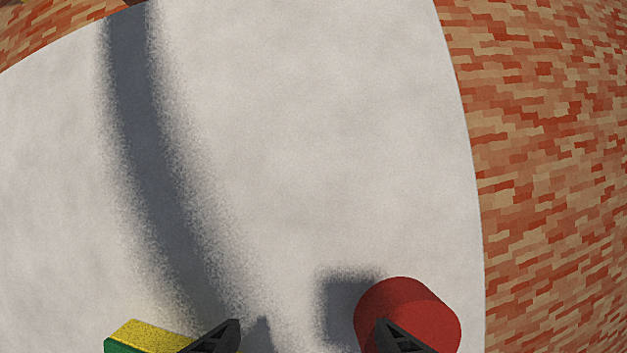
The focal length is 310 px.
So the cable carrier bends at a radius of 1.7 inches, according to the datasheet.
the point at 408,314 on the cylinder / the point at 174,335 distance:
5.9 inches
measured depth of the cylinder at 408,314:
5.7 inches
